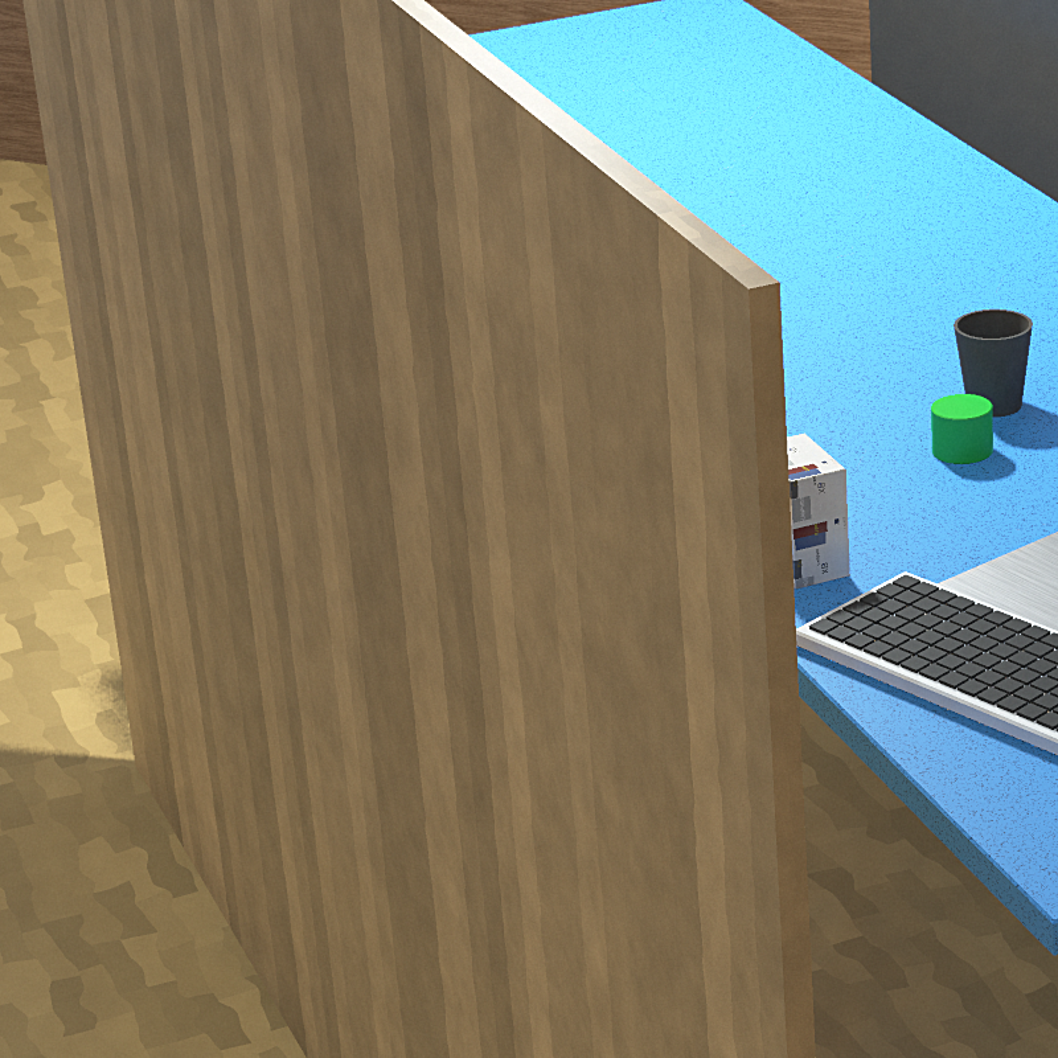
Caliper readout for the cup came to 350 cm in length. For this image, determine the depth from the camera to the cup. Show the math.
350 cm can't be right, so I'll go by the picture.
Real size ≈ 9.8 cm
Edges: (993, 310), (993, 417)
Apparent size = 417 − 310 = 107 px
Focal length ≈ 3410 px
Depth = focal length × real size / apparent size = 3410 × 9.8 / 107 = 312.3 cm
